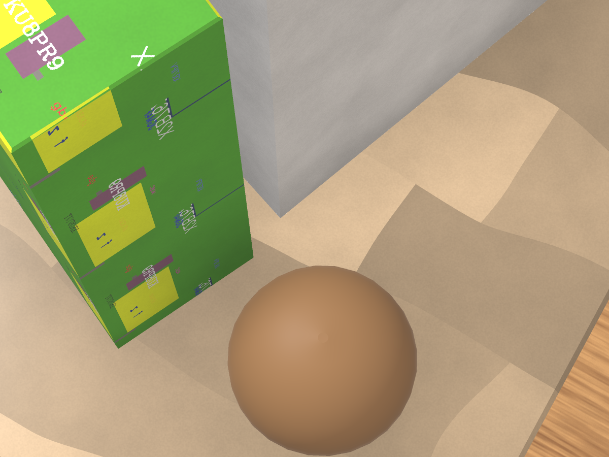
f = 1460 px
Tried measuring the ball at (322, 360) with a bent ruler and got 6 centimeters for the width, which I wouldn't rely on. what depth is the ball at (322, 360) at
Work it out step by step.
Physical span ≈ 6.5 cm
Edges: (250, 299), (393, 422)
Span in pixels = √((393 - 250)² + (422 - 299)²) = 189 px
Distance = focal length · physical span / span in pixels = 1460 · 6.5 / 189 = 50.2 cm
